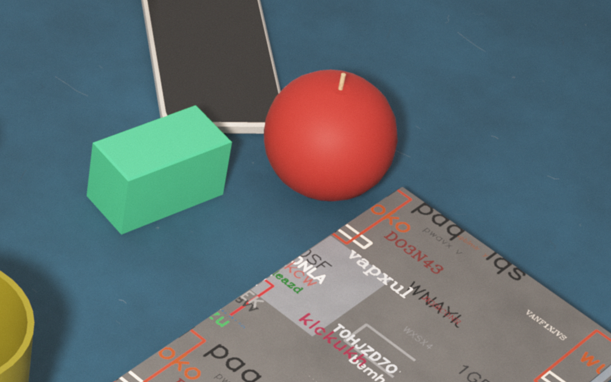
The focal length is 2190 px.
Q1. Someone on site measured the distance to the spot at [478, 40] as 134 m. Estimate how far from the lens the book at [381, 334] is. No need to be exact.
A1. About 112 cm.

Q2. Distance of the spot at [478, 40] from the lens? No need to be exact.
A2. Roughly 134 cm. The 134 m figure must have the wrong number or unit.

